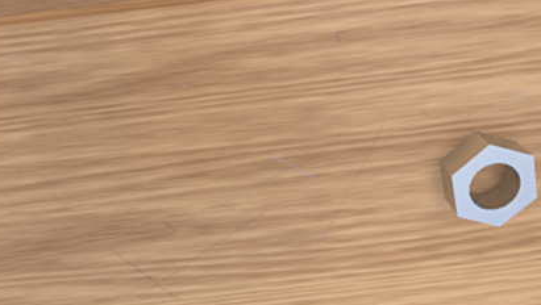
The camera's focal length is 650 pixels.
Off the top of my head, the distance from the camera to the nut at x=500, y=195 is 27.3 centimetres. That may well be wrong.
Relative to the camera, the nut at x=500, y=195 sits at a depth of 21.7 centimetres.
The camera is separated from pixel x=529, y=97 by 21.2 centimetres.
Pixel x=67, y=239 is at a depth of 22.1 centimetres.
